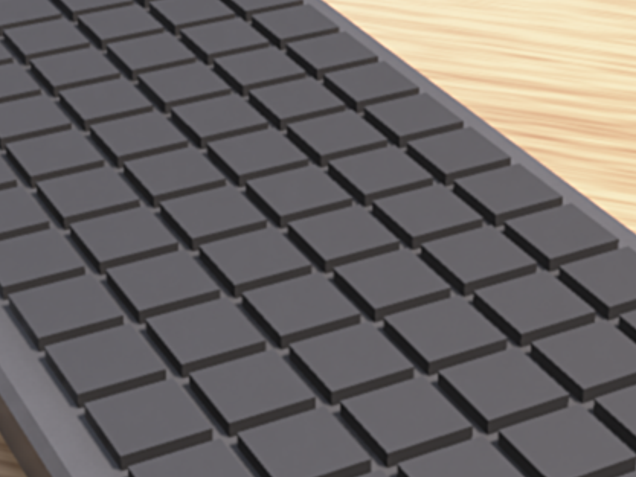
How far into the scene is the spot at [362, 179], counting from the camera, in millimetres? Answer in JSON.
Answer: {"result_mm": 362}
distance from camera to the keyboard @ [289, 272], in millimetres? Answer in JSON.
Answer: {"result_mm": 331}
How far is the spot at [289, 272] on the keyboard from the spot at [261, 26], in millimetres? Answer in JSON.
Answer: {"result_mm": 115}
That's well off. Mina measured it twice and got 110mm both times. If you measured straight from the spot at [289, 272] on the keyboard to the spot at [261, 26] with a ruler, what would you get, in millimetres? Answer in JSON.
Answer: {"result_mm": 110}
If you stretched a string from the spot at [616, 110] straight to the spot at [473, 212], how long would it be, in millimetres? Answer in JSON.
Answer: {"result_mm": 88}
